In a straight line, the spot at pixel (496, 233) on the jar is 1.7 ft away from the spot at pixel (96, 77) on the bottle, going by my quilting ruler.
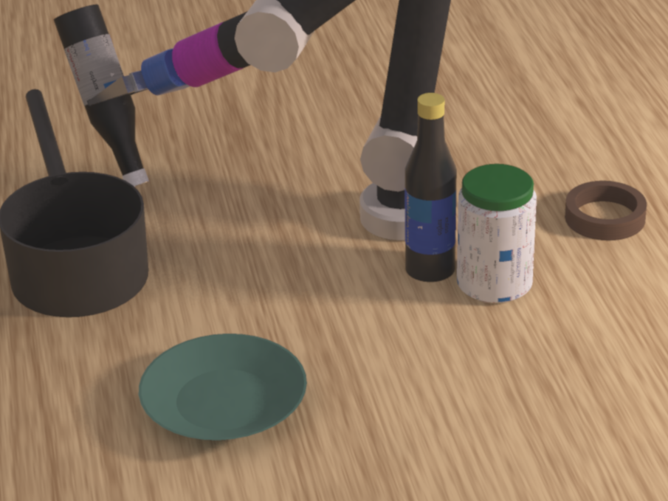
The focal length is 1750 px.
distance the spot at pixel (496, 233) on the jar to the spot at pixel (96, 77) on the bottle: 1.7 ft
